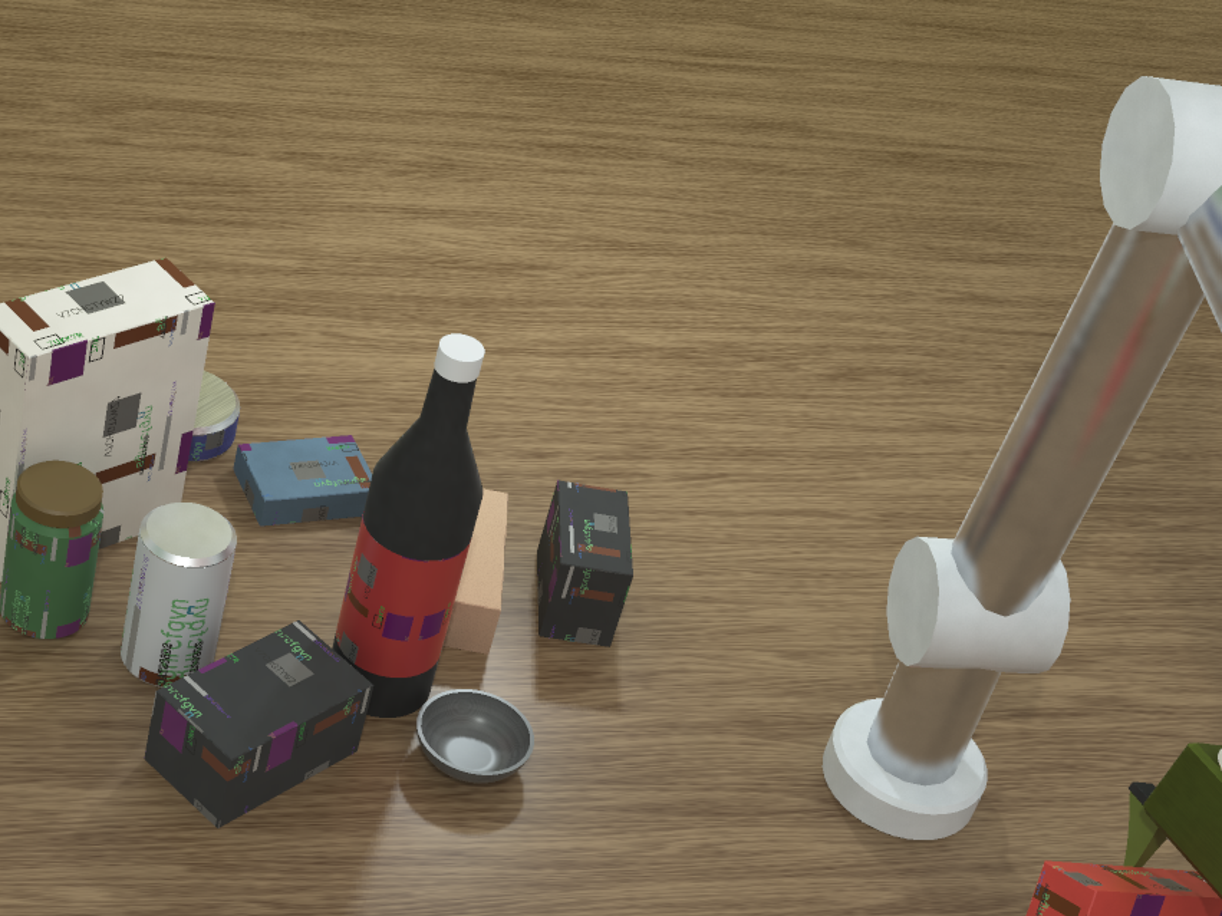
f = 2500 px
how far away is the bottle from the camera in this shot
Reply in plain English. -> The camera is 1.7m from the bottle.
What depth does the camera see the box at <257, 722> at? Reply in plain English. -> The box at <257, 722> sits about 1.7m away.
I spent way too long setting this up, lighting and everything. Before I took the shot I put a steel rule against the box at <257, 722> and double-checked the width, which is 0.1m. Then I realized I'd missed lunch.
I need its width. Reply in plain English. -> You said it's 0.1m.
